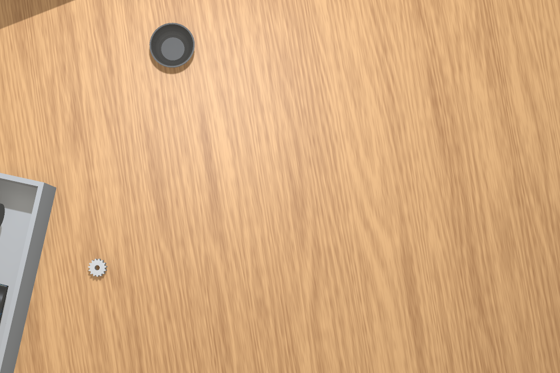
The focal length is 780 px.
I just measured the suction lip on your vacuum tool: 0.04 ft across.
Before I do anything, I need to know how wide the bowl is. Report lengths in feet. 0.3
